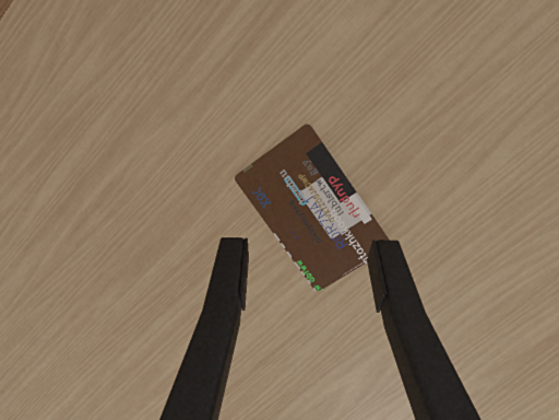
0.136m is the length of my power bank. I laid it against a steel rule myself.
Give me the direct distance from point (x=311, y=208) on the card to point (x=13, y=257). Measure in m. 0.202m
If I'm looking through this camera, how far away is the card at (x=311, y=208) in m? 0.223m
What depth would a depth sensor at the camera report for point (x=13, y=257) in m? 0.258m
